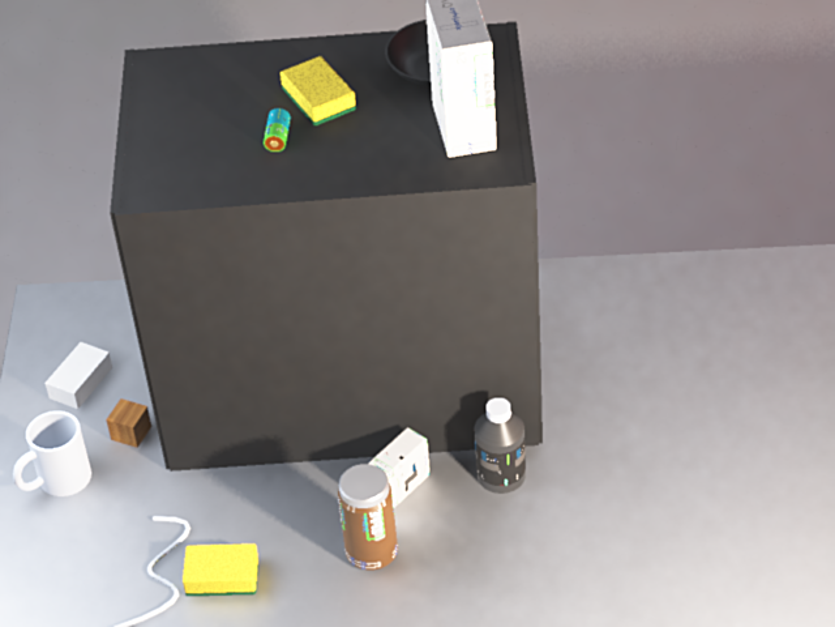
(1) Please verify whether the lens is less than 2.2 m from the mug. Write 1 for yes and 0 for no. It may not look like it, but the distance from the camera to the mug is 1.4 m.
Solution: 1.
